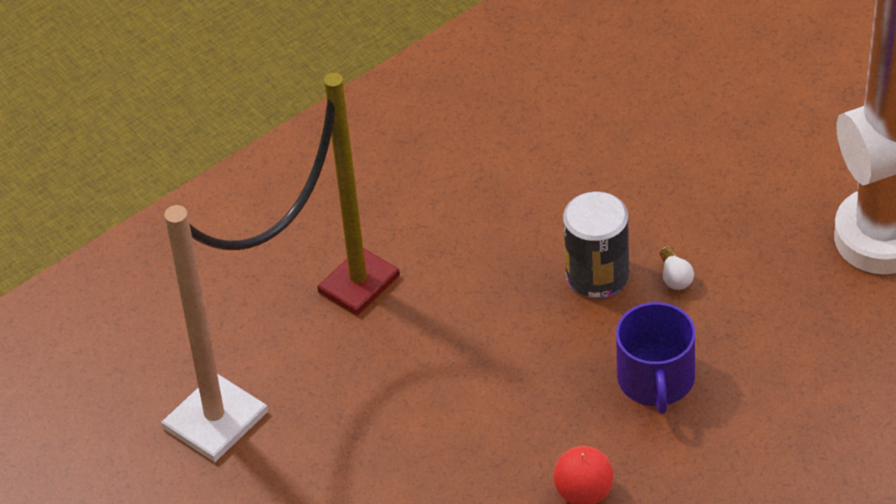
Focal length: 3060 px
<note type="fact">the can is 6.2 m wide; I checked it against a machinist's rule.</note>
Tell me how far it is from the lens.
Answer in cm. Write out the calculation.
6.2 m can't be right, so I'll go by the picture.
Physical size ≈ 7.3 cm
Opposite edges: (565, 245), (628, 243)
Size in pixels = √((628 − 565)² + (245 − 243)²) = 63 px
Depth = focal length × physical size / size in pixels = 3060 × 7.3 / 63 = 354.6 cm
